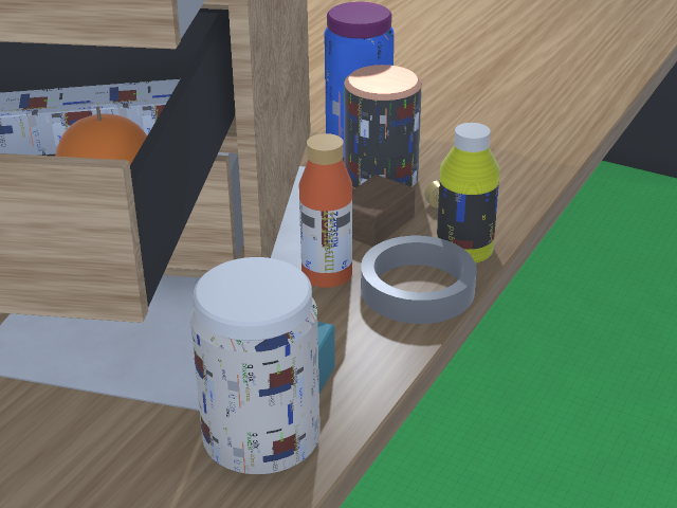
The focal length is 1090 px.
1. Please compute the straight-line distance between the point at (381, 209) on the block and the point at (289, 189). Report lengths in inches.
Roughly 4.6in in a straight line.
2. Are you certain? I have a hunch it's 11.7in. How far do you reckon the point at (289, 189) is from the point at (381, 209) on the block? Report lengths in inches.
~4.6in
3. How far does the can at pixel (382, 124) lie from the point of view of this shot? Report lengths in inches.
Around 40.5in.
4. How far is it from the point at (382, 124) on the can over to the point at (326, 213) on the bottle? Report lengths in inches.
They're about 6.3in apart.
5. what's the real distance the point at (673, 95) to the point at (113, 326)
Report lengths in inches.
Roughly 67in.
